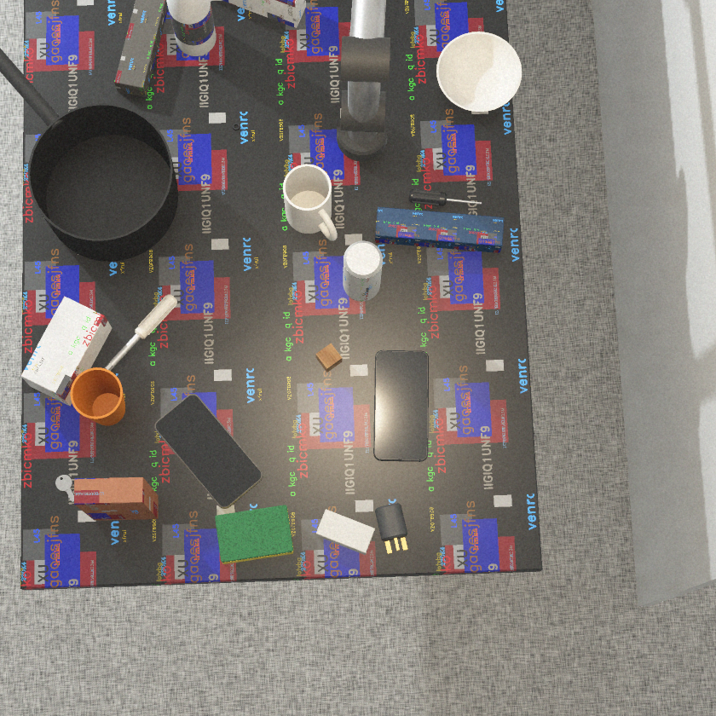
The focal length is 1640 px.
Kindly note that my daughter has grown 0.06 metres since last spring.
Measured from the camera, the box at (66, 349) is 2.24 metres away.
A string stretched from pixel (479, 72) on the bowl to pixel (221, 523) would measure 0.76 metres.
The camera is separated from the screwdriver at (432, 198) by 2.35 metres.
